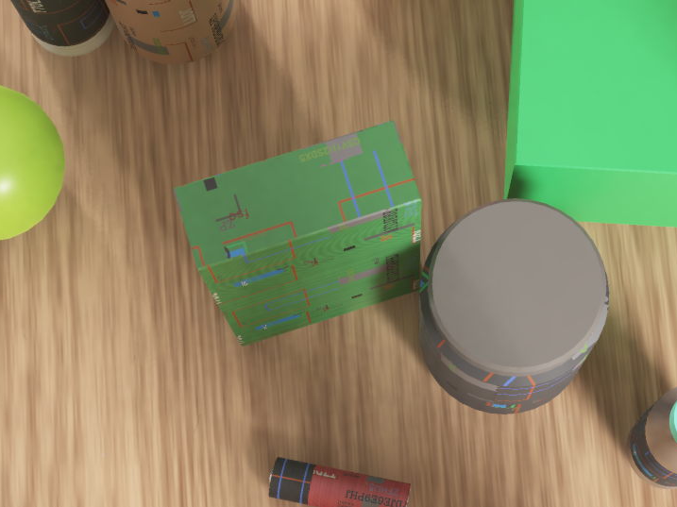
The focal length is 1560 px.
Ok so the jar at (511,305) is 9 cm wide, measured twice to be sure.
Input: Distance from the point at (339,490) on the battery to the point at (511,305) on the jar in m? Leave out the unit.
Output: 0.151
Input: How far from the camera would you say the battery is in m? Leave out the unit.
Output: 0.814
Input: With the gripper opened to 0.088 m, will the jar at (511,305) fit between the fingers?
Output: No
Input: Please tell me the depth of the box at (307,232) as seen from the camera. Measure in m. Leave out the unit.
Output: 0.678
